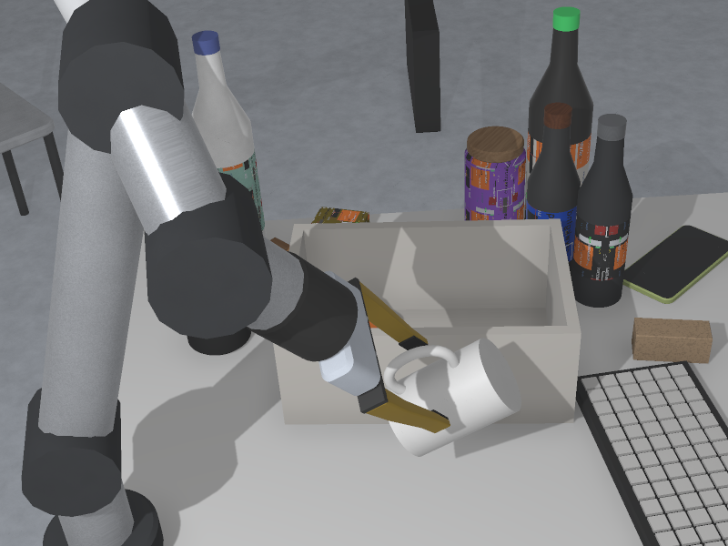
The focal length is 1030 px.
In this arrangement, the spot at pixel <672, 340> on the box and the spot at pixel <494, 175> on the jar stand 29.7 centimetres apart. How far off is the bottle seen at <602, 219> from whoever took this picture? 113.6 centimetres
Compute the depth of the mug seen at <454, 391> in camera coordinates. 90.7 centimetres
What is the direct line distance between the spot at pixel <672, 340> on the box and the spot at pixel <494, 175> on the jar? 29.7 centimetres
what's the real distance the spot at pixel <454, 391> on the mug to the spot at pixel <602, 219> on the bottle 33.7 centimetres
